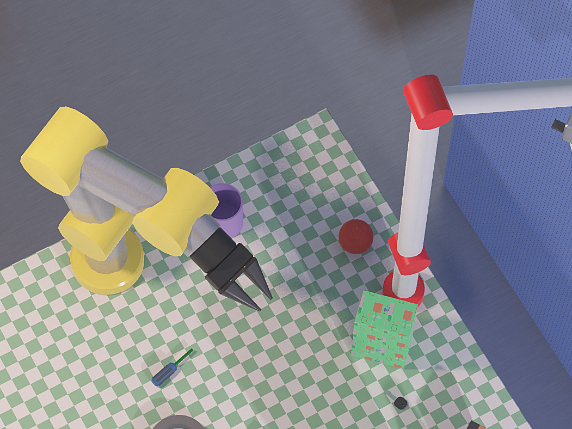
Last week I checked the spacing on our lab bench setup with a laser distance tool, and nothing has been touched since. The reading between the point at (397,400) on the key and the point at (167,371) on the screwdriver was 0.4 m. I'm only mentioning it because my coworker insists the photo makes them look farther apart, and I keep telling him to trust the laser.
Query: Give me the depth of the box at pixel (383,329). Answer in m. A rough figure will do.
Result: 3.5 m from the camera.
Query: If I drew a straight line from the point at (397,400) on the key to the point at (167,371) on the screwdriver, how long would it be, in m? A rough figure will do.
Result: I get 0.4 m.
